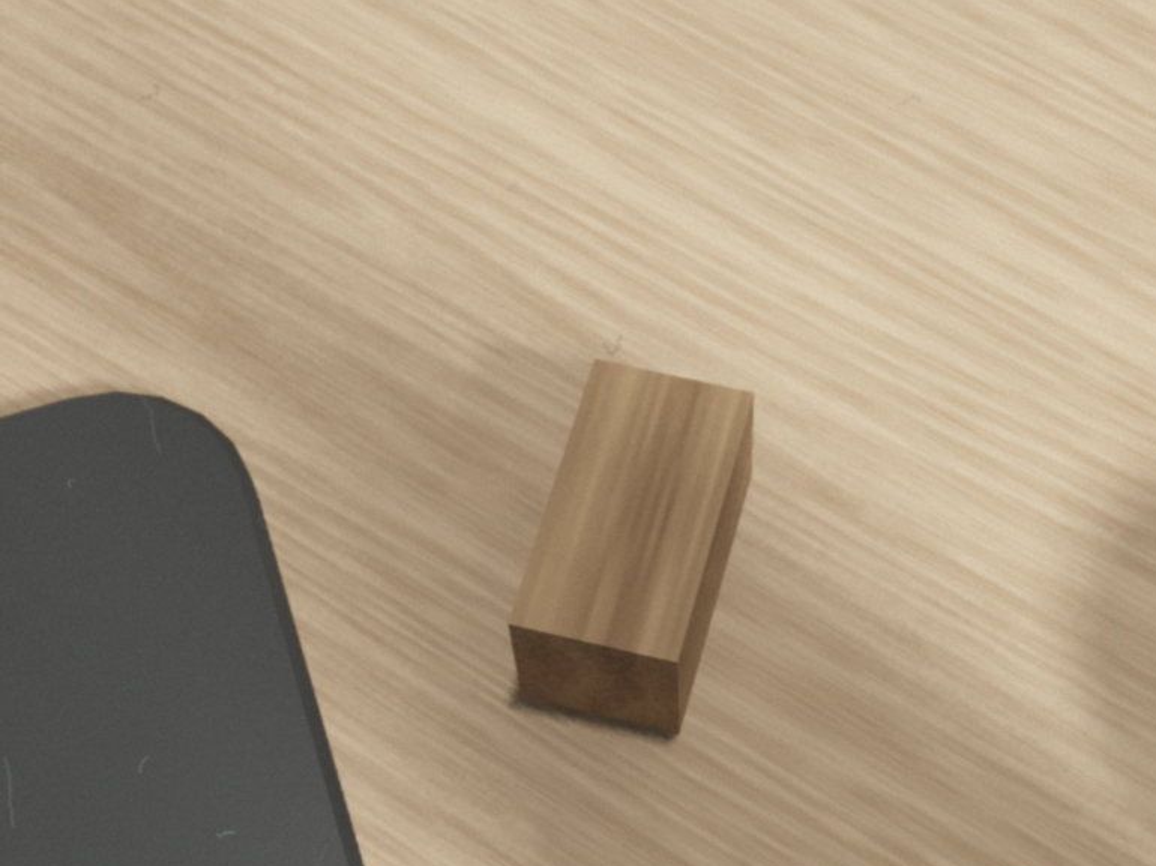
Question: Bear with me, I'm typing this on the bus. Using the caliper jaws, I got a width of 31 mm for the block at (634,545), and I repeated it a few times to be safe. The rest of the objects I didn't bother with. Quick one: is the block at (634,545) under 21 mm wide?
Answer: nope

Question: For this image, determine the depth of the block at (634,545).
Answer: 346 mm

